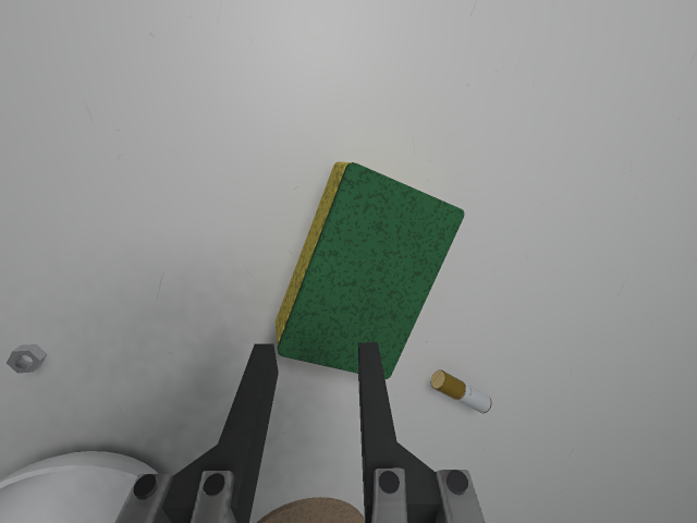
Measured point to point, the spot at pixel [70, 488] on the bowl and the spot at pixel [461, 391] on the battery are 255 mm apart.
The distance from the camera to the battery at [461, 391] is 248 mm.
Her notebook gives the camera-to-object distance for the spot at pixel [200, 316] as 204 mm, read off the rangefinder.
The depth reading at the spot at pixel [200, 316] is 204 mm.
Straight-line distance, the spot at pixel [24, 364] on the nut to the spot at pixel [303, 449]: 173 mm.
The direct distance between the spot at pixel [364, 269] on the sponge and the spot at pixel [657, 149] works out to 236 mm.
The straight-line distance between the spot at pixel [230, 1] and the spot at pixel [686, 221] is 350 mm.
